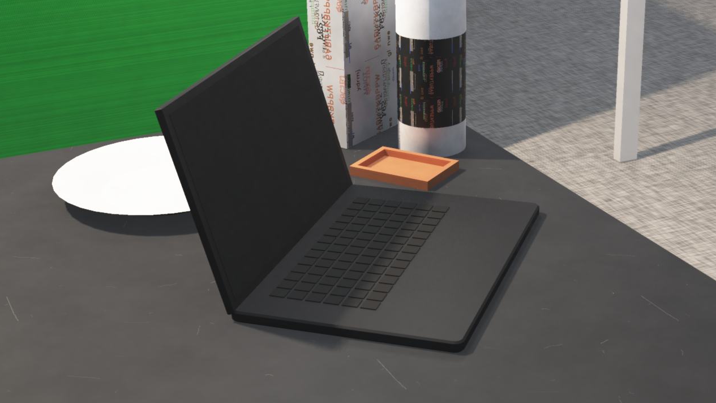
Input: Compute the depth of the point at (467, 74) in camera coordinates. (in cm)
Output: 419 cm
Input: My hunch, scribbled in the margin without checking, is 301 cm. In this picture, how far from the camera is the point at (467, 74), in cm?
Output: 419 cm
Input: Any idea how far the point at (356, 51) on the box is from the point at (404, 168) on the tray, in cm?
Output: 17 cm
